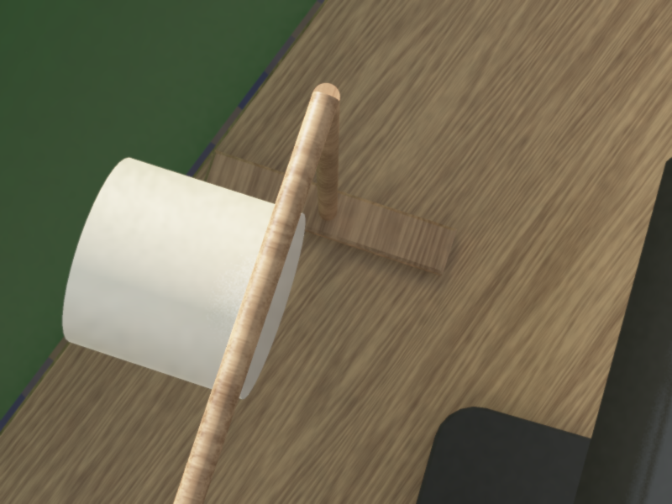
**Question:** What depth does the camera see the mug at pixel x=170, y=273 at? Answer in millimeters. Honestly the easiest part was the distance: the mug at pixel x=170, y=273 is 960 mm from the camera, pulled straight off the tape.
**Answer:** 960 mm

